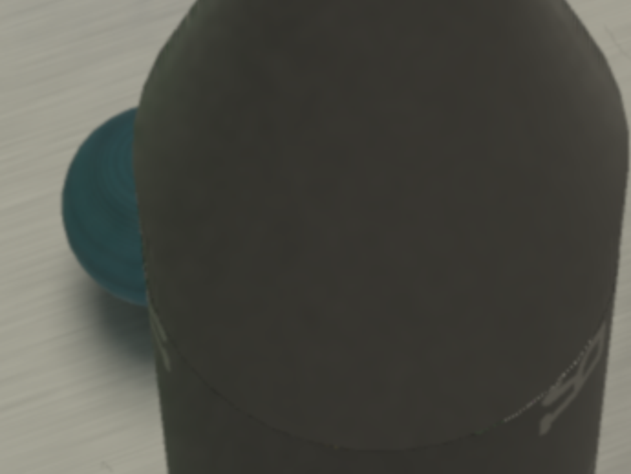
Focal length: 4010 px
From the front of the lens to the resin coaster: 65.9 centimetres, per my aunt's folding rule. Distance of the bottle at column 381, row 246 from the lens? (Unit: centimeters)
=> 45.6 centimetres
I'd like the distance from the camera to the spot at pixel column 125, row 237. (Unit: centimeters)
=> 60.5 centimetres
